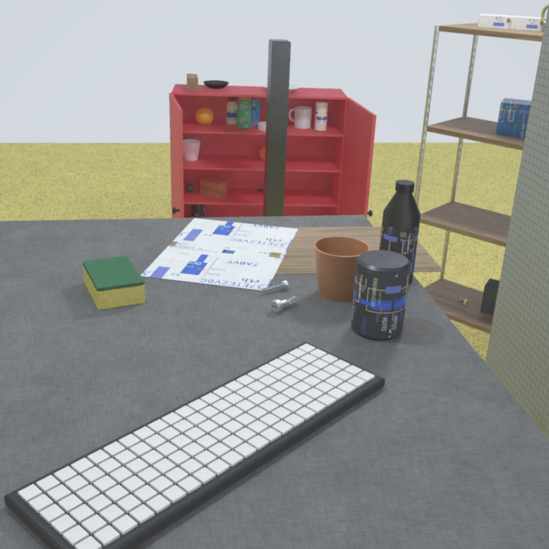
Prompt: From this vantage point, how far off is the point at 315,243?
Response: around 1.125 meters

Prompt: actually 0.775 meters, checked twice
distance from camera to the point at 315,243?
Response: 0.775 meters

